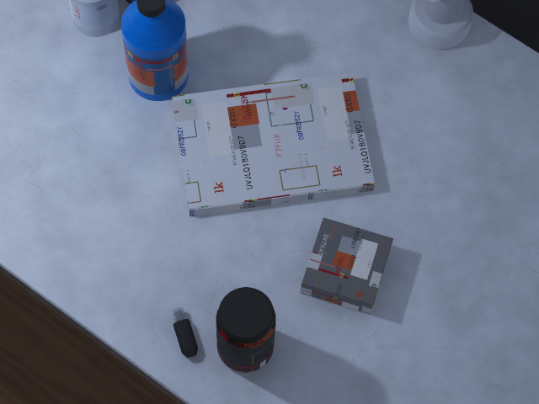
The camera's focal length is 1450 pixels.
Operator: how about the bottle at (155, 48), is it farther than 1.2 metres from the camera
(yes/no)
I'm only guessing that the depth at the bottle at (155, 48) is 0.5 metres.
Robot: yes
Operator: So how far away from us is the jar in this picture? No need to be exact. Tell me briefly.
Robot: Estimated at 1.4 metres.
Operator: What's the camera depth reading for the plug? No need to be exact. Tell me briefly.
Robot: Approximately 1.5 metres.
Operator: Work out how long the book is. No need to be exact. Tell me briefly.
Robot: 0.2 metres or so.
